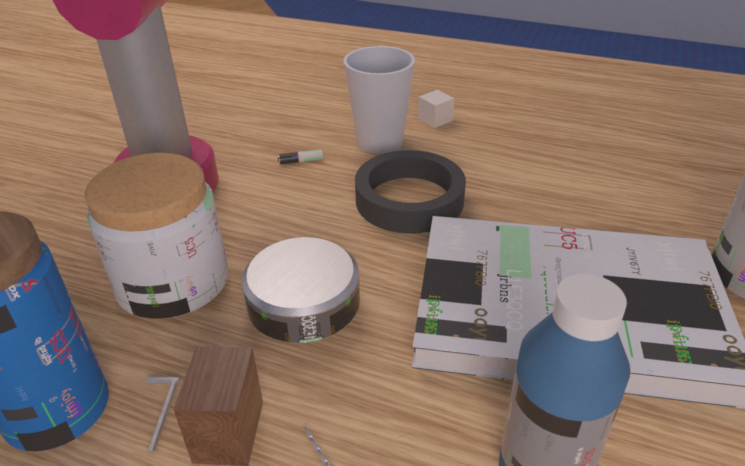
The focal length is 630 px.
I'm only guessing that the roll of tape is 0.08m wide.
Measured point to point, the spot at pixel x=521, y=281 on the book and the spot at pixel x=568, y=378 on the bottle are 0.18m apart.
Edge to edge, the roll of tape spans 0.1m.
